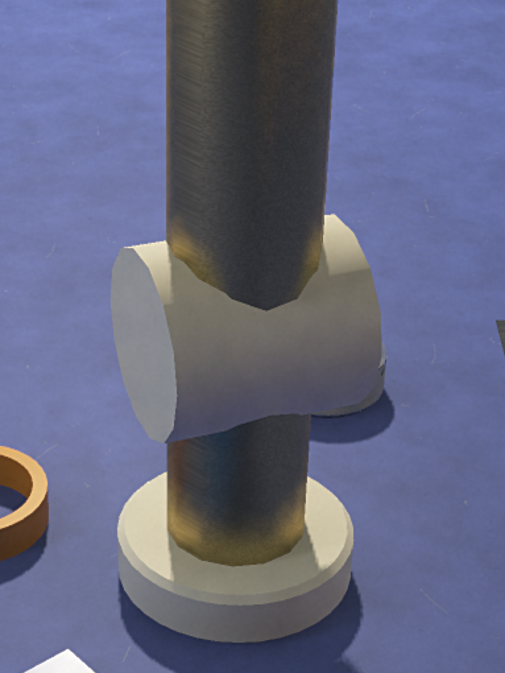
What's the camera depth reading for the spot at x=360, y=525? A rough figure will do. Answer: ~0.95 metres
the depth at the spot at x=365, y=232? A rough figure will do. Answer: ~1.3 metres
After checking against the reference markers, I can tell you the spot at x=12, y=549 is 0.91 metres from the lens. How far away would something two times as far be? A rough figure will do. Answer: 1.82 metres
